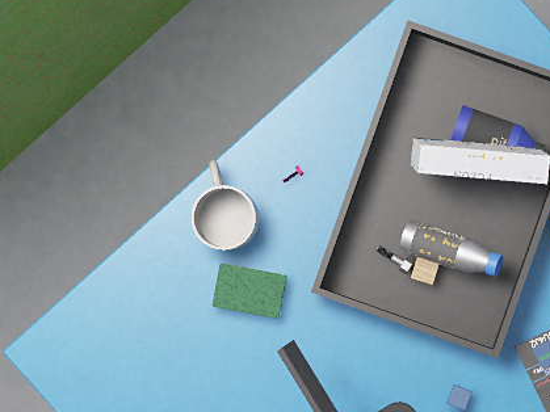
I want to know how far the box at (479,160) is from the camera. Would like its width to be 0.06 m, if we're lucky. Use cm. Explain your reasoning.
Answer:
Real size ≈ 4.5 cm
Endpoints: (478, 178), (481, 144)
Apparent size = √((481 - 478)² + (178 - 144)²) = 34 px
Focal length ≈ 2830 px
Depth = focal length × real size / apparent size = 2830 × 4.5 / 34 = 374.6 cm
